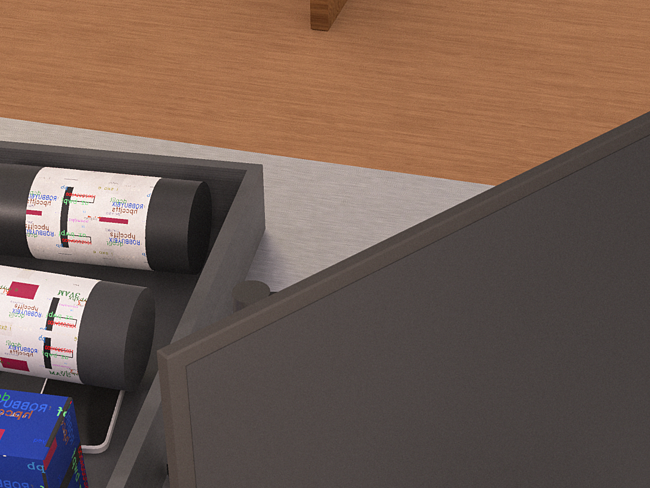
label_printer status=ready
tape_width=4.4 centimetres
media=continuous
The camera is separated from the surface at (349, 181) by 151.8 centimetres.
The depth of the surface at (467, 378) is 77.7 centimetres.
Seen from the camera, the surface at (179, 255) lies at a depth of 133.2 centimetres.
